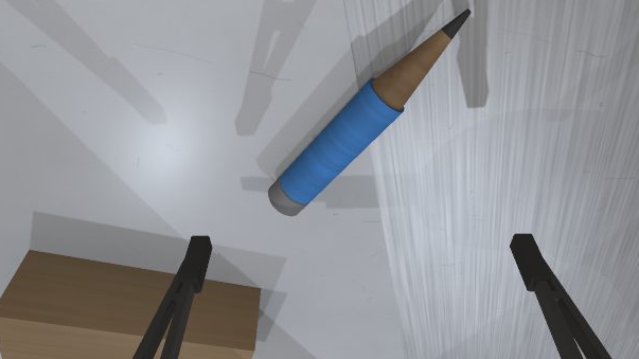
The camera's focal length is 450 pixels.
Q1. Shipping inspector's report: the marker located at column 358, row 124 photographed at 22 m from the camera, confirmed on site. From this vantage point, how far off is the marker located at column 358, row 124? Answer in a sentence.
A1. I think there's been a mix-up: it looks like 0.146 m, not 22 m.

